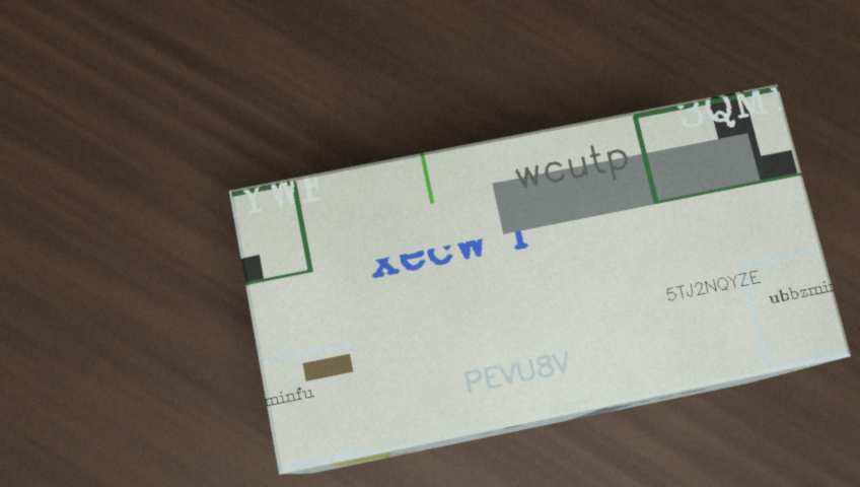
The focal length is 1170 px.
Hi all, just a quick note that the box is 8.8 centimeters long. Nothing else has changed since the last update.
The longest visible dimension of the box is 8.8 centimeters.
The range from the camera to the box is 18 centimeters.
